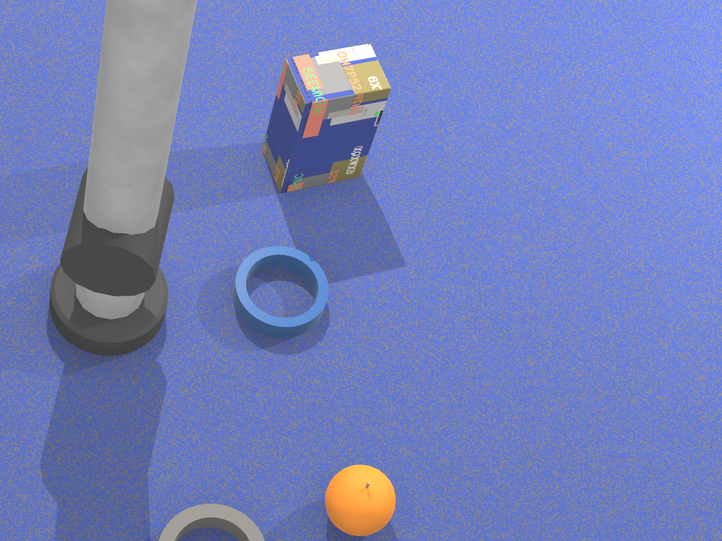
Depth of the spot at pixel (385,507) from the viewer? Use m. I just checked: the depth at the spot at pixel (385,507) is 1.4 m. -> 1.4 m
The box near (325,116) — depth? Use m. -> 1.52 m
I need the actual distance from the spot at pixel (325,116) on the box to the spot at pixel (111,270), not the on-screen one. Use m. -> 0.27 m
